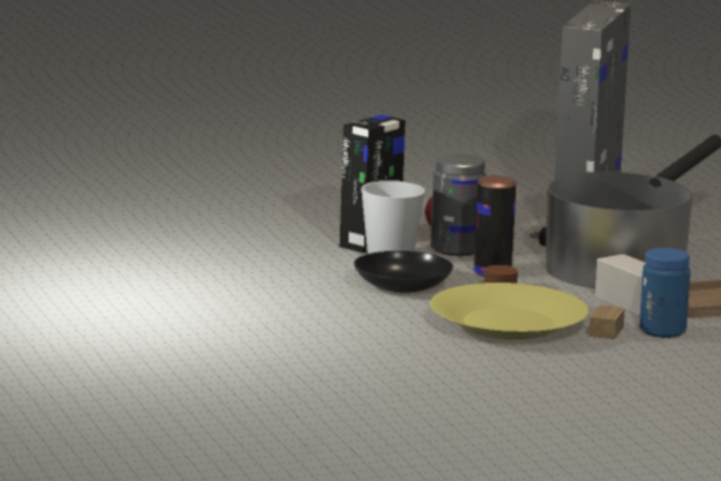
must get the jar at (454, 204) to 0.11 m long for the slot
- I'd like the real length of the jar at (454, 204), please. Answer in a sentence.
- The true length of the jar at (454, 204), not its pixel size, is 0.14 m.
